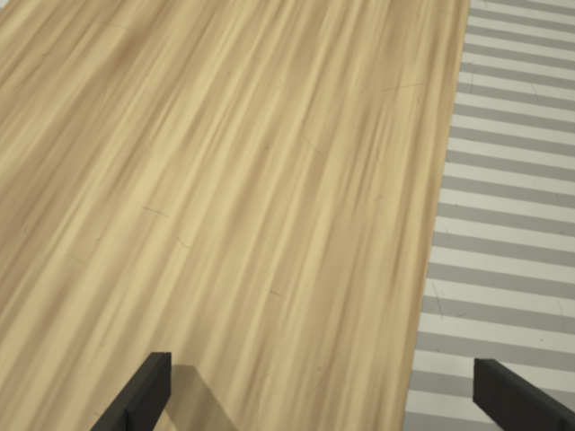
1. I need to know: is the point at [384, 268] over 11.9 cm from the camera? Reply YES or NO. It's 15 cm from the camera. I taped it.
YES
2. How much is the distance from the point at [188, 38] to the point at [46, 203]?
9.3 cm
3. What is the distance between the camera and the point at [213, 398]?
It's 12.5 cm away.
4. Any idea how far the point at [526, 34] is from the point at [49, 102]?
Straight line: 22.1 cm.
